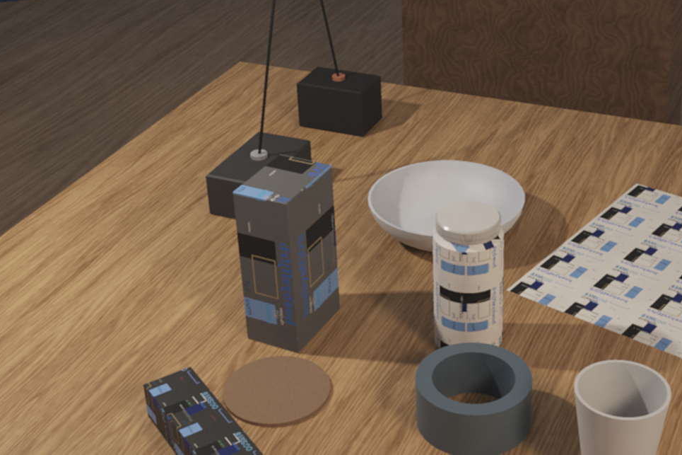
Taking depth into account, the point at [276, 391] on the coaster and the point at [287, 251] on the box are 13.5 cm apart.
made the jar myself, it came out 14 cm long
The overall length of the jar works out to 14 cm.
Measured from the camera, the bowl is 147.6 cm away.
